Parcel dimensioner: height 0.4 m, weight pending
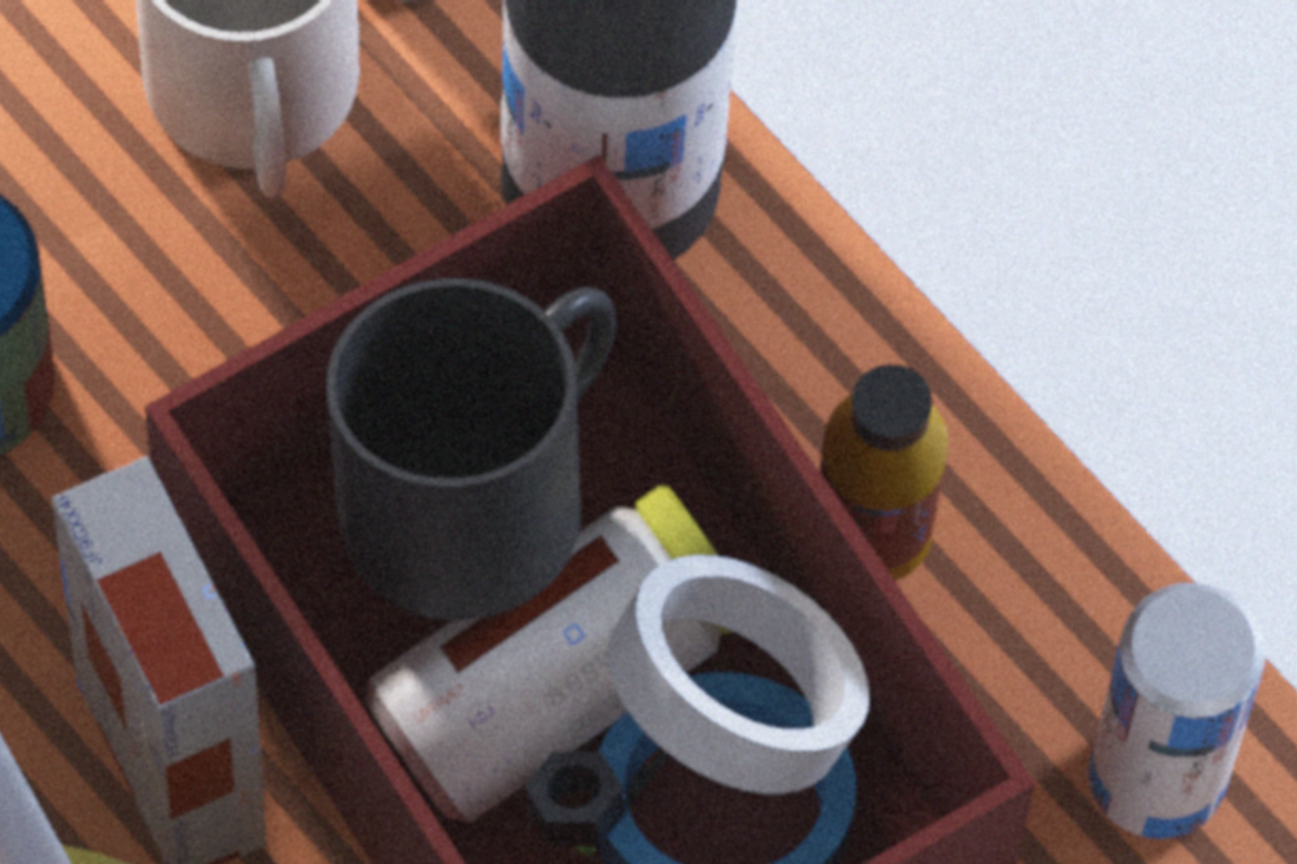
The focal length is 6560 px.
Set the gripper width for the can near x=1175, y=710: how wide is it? I'd say 0.05 m.
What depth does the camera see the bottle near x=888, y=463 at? It's 2.46 m away.
